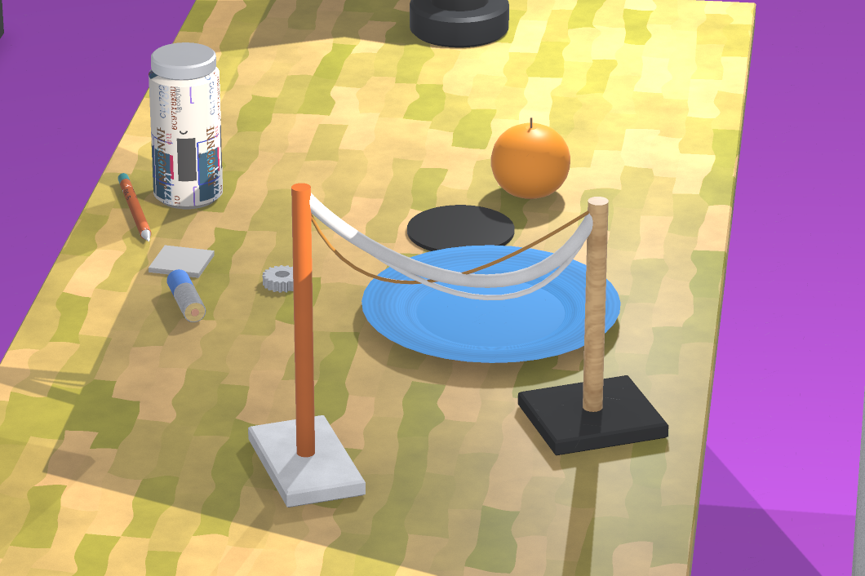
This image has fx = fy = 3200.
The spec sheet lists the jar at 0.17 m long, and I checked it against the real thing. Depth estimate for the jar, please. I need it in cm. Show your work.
Actual size ≈ 17.0 cm, as given
Edges: (182, 42), (189, 208)
Size in pixels = √((189 - 182)² + (208 - 42)²) = 166 px
Depth = focal length · actual size / size in pixels = 3200 · 17.0 / 166 = 327.7 cm
